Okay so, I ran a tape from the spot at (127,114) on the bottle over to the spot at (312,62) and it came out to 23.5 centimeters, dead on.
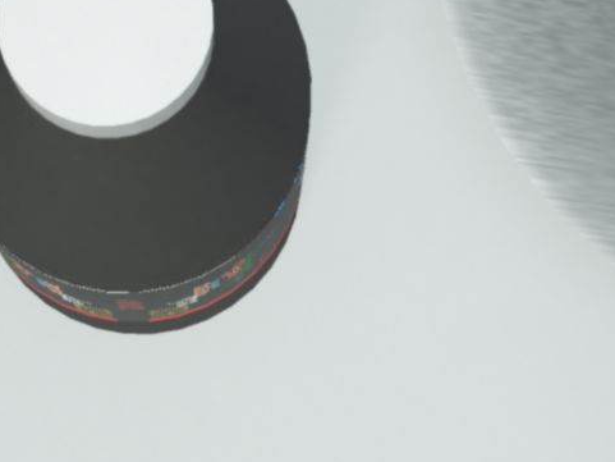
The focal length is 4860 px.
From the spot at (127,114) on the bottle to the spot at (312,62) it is 23.5 centimeters.
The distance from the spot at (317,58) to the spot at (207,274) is 12.3 centimeters.
